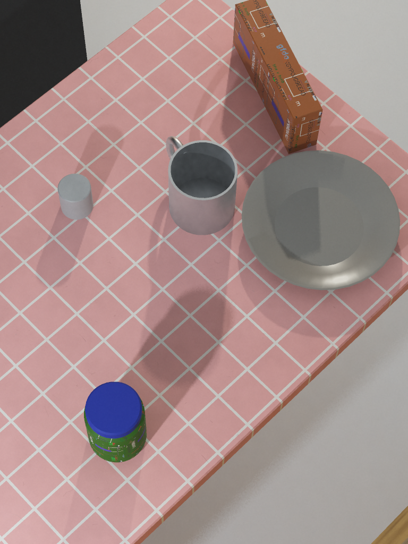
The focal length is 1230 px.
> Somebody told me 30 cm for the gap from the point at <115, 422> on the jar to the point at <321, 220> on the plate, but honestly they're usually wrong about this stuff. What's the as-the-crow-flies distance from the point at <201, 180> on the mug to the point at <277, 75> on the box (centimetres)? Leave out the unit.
17
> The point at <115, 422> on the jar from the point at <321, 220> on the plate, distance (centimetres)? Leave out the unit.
40
